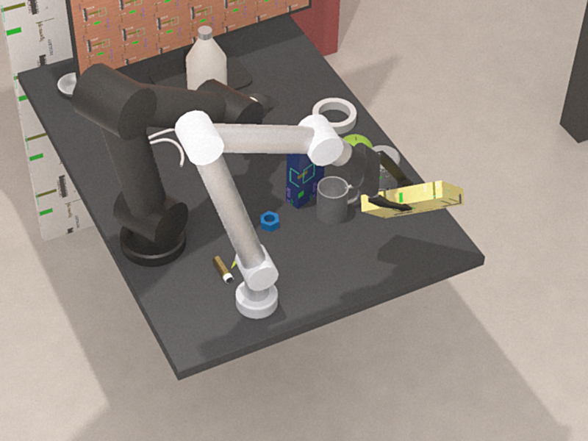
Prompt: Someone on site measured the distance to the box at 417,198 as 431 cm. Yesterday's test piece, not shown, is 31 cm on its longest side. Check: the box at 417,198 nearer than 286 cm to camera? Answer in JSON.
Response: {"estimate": false}

